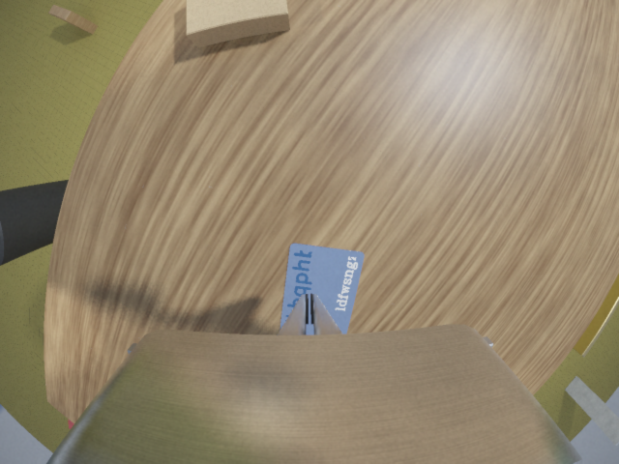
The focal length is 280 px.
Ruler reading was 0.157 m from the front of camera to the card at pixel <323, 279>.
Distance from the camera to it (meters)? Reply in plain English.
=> The range from the camera to the card at pixel <323, 279> is 0.157 m.
